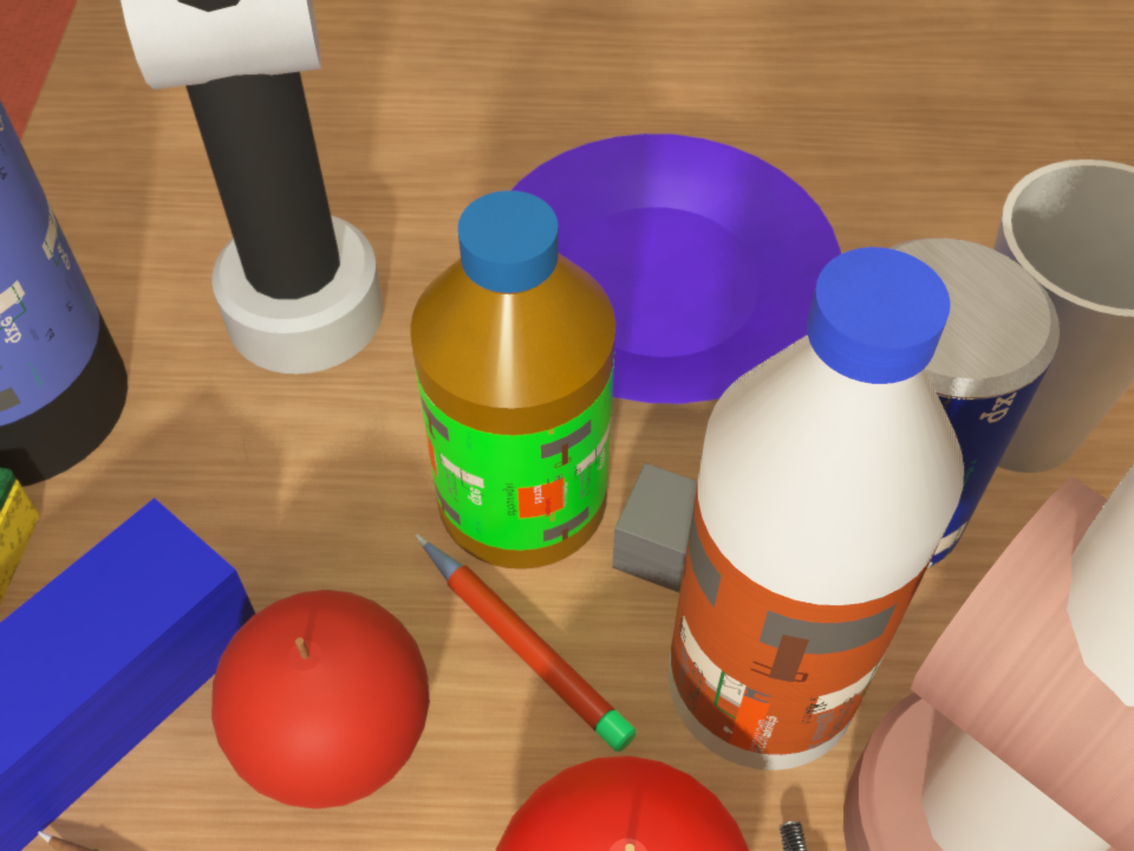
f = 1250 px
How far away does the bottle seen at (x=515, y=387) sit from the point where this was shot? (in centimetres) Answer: About 39.1 cm
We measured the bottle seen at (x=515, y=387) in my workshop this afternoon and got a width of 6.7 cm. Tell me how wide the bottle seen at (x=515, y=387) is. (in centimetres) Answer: 6.7 cm
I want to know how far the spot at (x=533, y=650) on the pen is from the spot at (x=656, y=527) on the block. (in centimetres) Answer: About 6.6 cm
